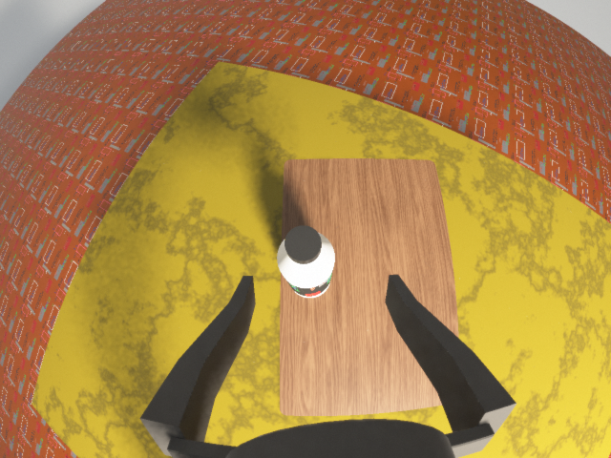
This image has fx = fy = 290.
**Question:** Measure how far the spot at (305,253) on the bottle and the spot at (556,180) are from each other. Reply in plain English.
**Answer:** The vector from the spot at (305,253) on the bottle to the spot at (556,180) has a length of 193 centimeters.

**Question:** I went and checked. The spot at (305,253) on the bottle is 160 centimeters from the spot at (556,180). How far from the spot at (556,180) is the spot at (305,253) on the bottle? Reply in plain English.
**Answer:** In the real scene, the spot at (305,253) on the bottle and the spot at (556,180) are separated by 160 centimeters, point to point.

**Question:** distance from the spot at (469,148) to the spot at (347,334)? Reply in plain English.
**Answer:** As the crow flies, the spot at (469,148) to the spot at (347,334) is 31 centimeters.

